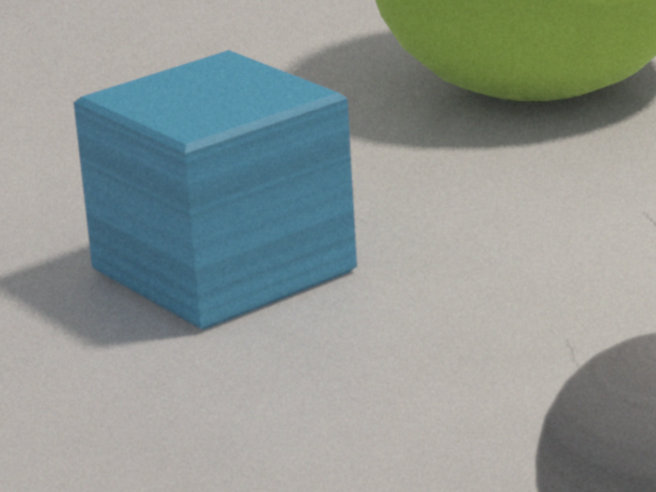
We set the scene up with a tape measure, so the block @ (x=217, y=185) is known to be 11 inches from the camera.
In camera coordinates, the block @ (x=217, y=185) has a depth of 11 inches.
